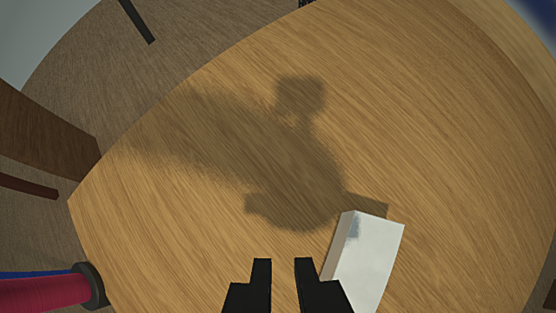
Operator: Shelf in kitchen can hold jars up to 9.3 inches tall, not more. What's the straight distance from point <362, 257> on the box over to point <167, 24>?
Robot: Around 89.1 inches.
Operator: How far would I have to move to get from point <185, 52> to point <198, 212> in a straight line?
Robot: Around 63.6 inches.
